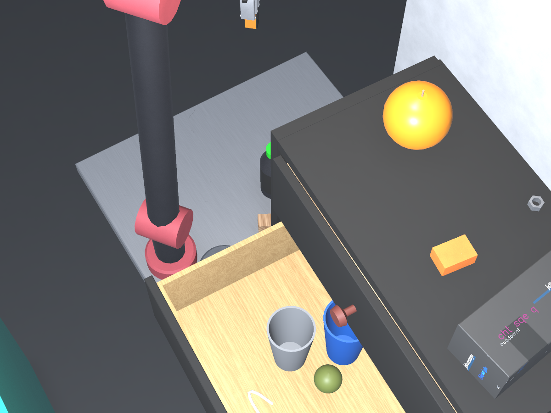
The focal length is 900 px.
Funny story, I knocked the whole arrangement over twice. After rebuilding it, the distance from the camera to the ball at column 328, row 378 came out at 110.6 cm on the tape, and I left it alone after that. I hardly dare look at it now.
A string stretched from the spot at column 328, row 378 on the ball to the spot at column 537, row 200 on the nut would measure 33.7 cm.
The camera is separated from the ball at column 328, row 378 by 110.6 cm.
